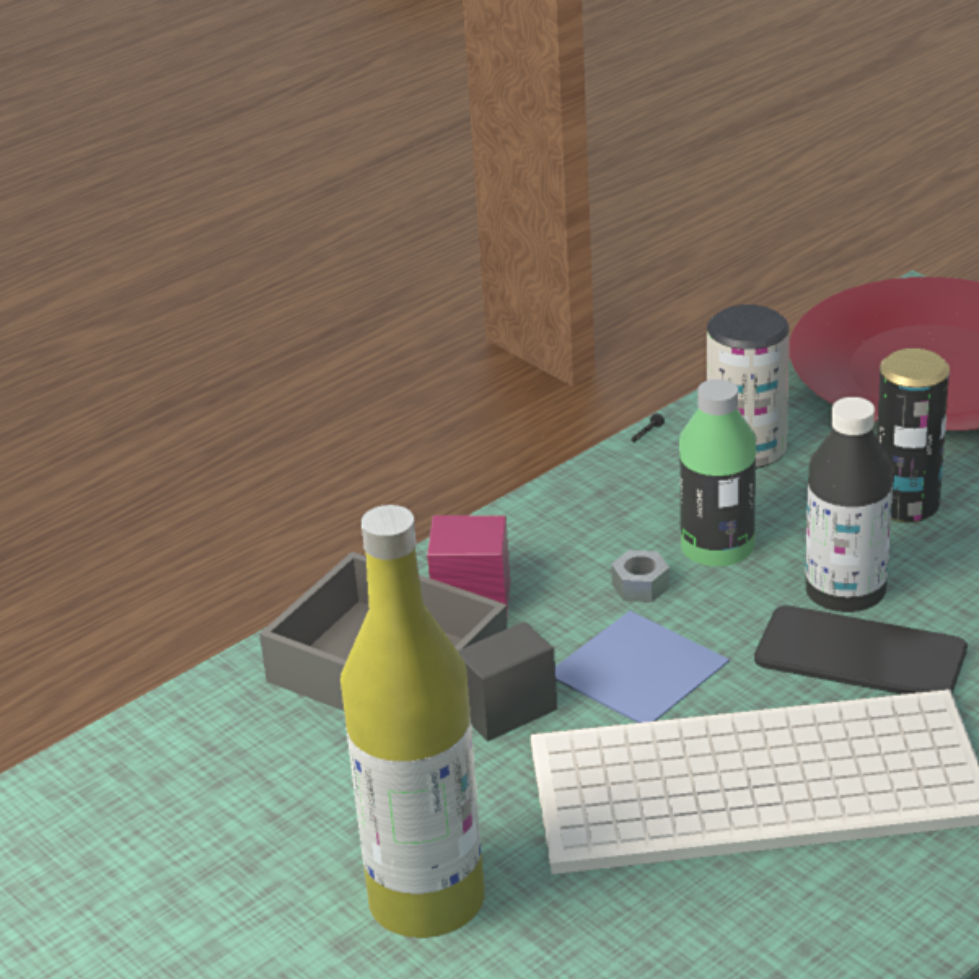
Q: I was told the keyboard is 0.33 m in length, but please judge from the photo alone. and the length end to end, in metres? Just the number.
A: 0.3
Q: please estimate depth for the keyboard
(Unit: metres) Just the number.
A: 1.58
